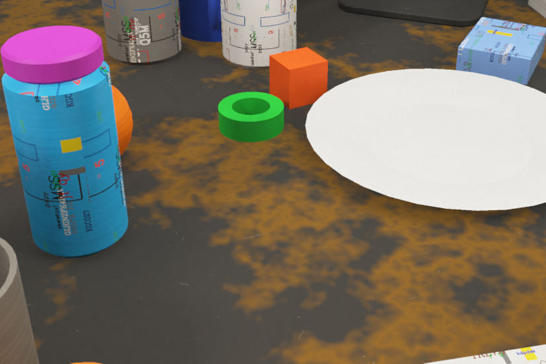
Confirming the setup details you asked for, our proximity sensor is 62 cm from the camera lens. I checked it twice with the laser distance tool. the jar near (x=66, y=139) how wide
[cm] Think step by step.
Depth ≈ 44.2 cm
Edge pixels: (16, 151), (116, 131)
Span in pixels = √((116 − 16)² + (151 − 131)²) = 102 px
Focal length ≈ 740 px
Actual span = depth × span in pixels / focal length = 44.2 × 102 / 740 = 6.1 cm
